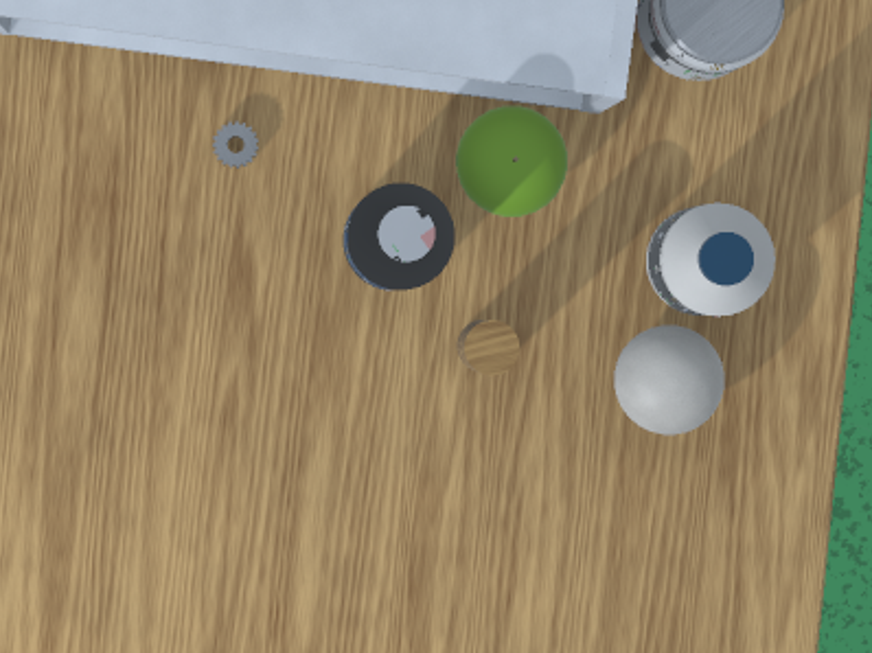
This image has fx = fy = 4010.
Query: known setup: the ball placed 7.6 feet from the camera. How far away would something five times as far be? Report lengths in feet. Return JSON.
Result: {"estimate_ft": 38}
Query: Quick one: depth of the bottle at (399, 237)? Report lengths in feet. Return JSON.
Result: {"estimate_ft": 7.1}
